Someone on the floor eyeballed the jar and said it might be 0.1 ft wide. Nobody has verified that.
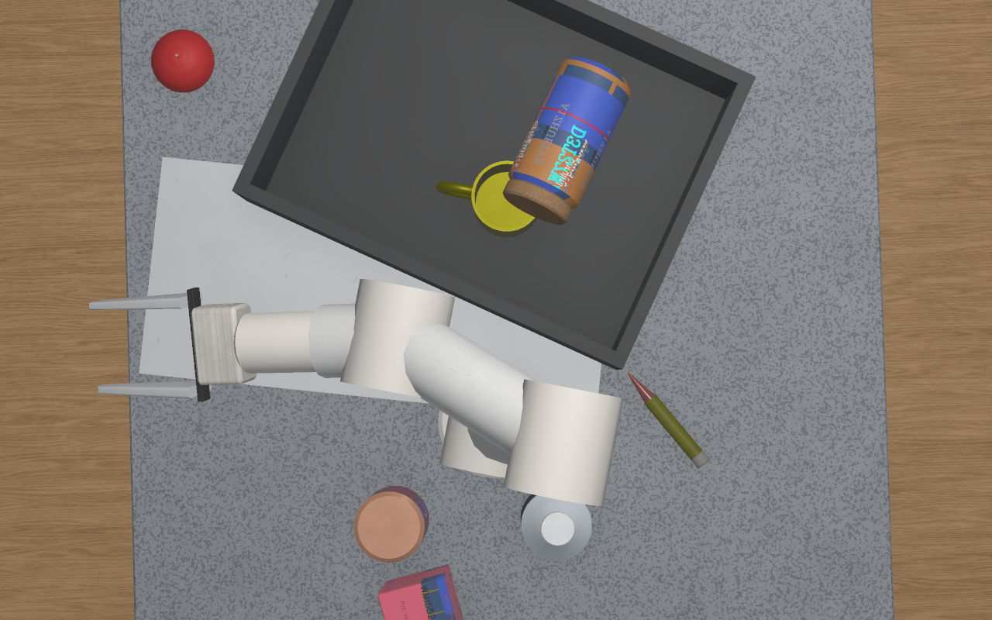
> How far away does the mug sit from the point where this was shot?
approximately 7.1 ft
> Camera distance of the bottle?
approximately 6.5 ft
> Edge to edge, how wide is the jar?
approximately 0.2 ft
